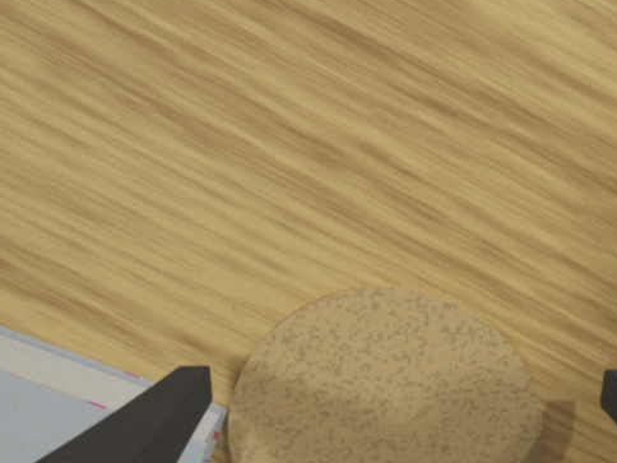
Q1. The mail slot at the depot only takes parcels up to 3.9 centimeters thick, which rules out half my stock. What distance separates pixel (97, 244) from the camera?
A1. 12.9 centimeters

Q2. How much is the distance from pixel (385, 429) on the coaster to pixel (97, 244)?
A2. 9.4 centimeters

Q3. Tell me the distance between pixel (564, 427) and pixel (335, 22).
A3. 12.4 centimeters

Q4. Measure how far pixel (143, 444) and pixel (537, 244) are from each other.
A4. 10.1 centimeters

